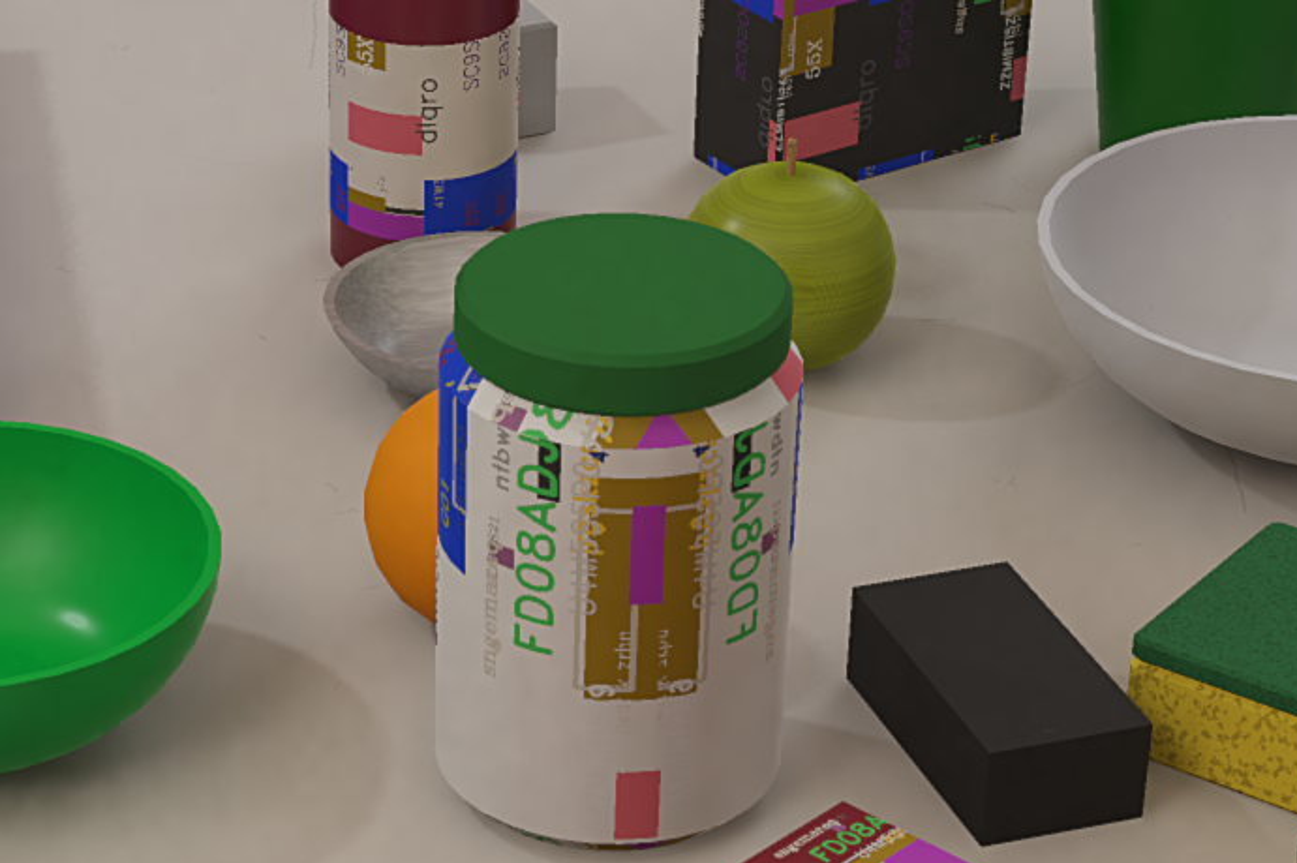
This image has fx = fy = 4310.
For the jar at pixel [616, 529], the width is 7.9 centimeters.
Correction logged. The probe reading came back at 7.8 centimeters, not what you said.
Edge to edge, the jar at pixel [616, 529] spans 7.8 centimeters.
